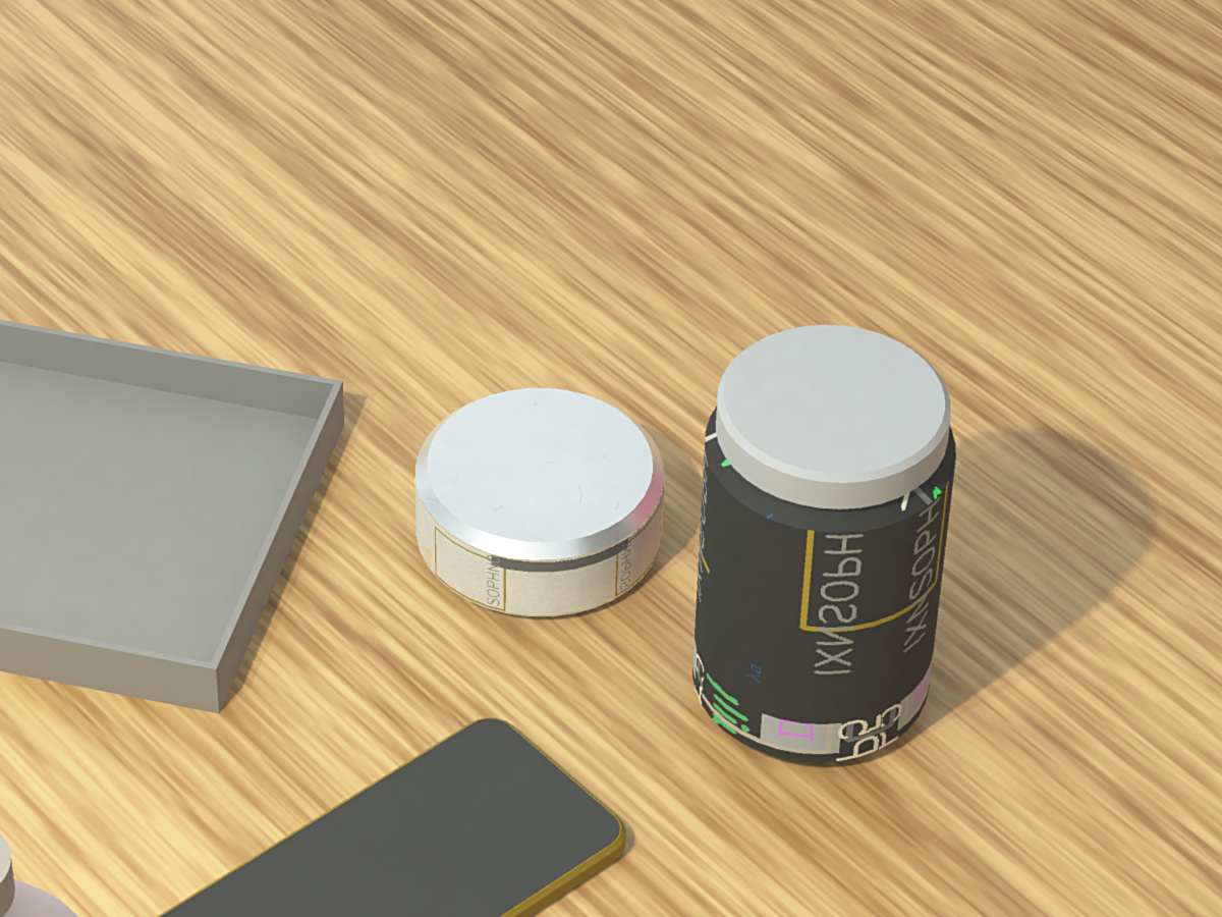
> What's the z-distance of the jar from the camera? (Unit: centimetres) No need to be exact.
115 cm or so.
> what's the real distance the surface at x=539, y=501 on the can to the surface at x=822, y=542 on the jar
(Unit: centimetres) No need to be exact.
Estimated: 14 cm.
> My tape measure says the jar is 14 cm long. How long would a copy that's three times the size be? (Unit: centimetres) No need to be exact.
Going by the figure you gave, it's 42 cm.
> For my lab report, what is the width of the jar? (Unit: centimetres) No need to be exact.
8 cm wide.
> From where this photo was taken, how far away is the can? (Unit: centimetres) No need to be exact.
That's 123 cm.
